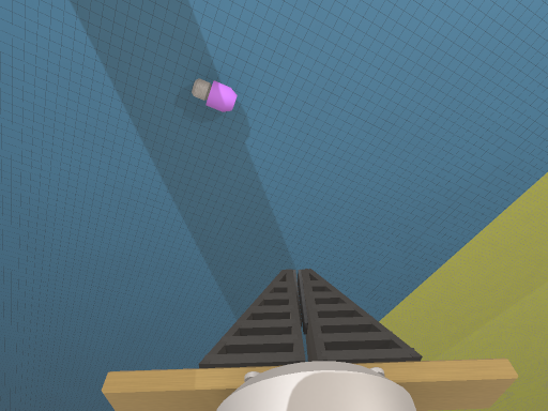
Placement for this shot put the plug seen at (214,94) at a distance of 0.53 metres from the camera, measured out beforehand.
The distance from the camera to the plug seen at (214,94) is 0.53 metres.
